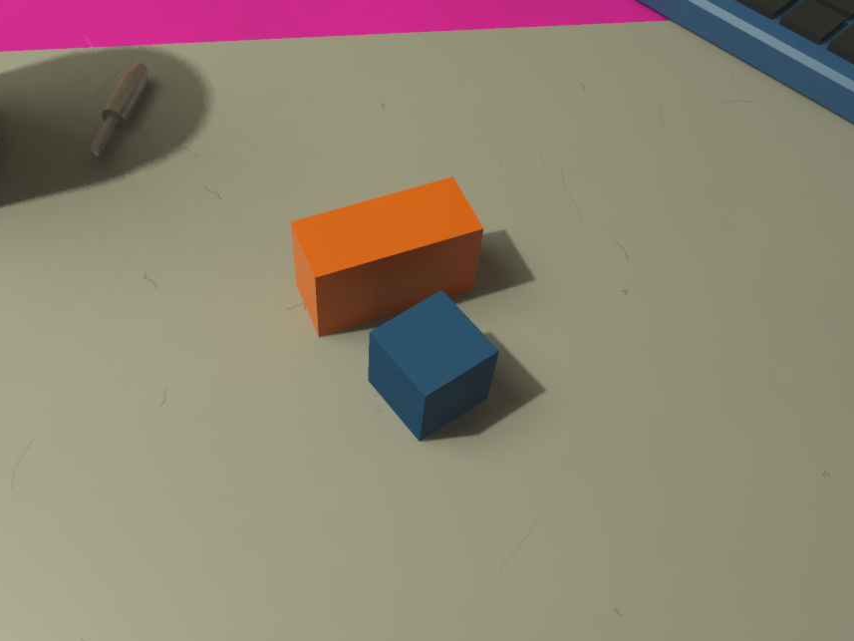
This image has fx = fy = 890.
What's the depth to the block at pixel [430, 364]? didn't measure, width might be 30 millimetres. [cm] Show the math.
Real size ≈ 3.2 cm
Edge pixels: (386, 400), (474, 326)
Apparent size = sqrt((474 - 386)^2 + (400 - 326)^2) = 115 px
Depth = focal length * real size / apparent size = 890 * 3.2 / 115 = 24.8 cm
